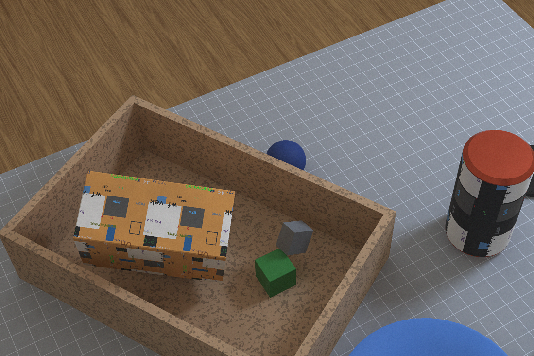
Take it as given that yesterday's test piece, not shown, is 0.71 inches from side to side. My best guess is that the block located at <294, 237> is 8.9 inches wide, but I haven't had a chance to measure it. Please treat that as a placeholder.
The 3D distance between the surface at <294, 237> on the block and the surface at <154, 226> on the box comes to 5.4 inches.
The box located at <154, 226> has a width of 5 inches.
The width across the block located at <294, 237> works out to 1.1 inches.
